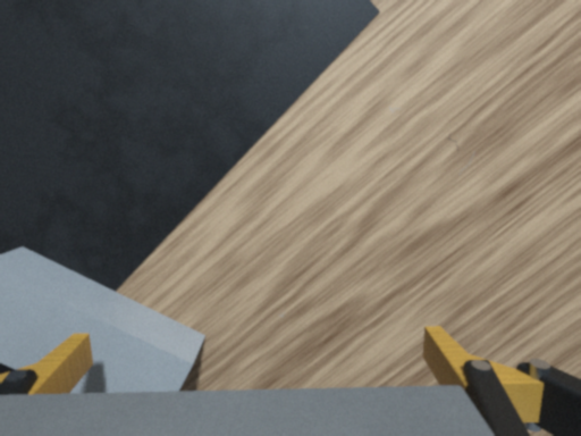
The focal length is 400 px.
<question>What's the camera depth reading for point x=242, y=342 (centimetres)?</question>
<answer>17.3</answer>
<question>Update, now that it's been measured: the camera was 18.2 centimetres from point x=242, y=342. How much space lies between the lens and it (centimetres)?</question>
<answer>18.2</answer>
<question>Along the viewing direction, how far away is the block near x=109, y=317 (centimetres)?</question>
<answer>15.7</answer>
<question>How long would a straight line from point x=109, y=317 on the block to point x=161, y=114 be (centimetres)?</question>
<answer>8.3</answer>
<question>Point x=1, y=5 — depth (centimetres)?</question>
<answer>15.7</answer>
